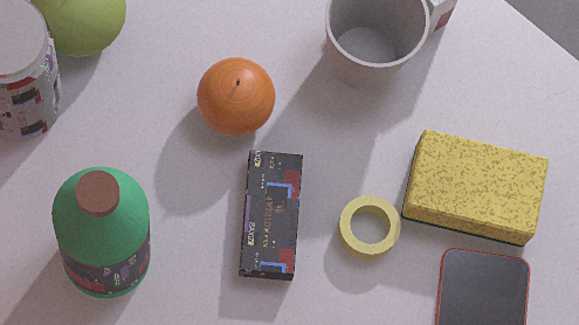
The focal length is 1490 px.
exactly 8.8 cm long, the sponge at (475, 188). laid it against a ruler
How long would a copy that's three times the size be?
26.4 cm.
